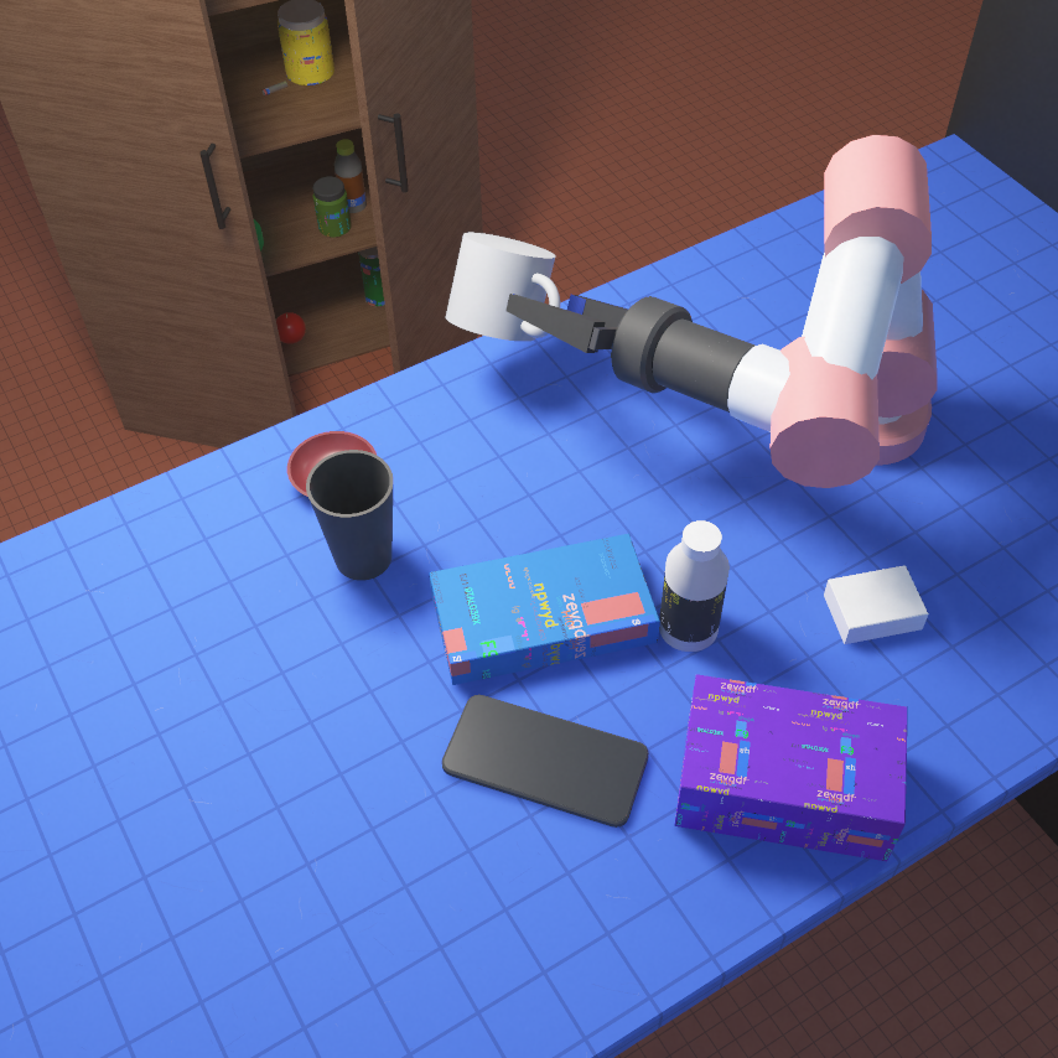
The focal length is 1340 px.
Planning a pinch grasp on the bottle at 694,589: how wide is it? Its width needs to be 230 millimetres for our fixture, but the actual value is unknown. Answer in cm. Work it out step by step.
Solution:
Distance from the camera ≈ 105.9 cm
Endpoints: (664, 580), (725, 591)
Apparent size = √((725 − 664)² + (591 − 580)²) = 62 px
Physical size = distance from the camera × apparent size / focal length = 105.9 × 62 / 1340 = 4.9 cm
